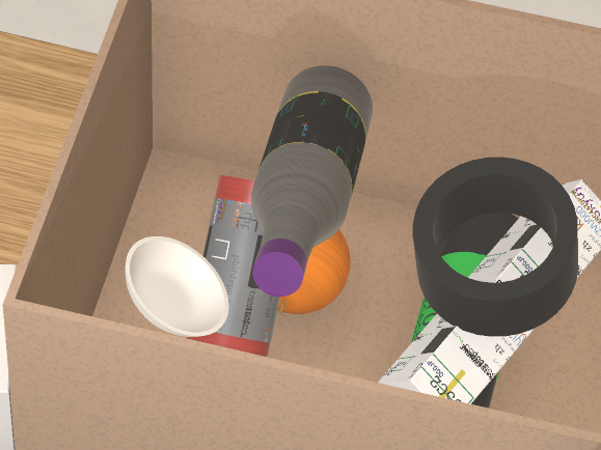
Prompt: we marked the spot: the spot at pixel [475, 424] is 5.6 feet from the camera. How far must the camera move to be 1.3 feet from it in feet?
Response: It works out to 4.3 feet.

